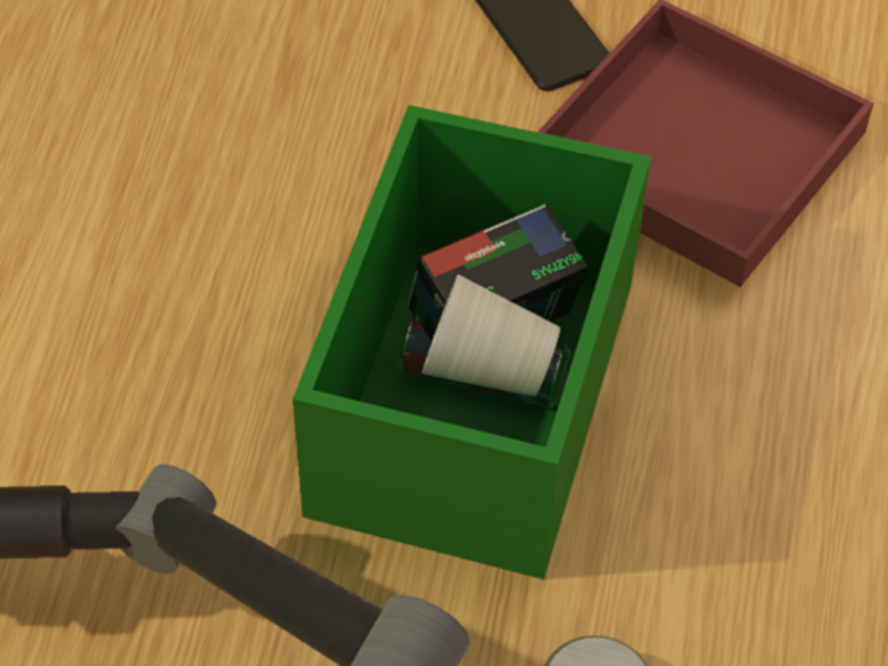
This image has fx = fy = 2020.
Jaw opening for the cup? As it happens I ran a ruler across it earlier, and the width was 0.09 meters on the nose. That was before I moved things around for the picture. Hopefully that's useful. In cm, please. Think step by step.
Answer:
Real size = 9.0 cm (as stated)
Answer: 9.0 cm
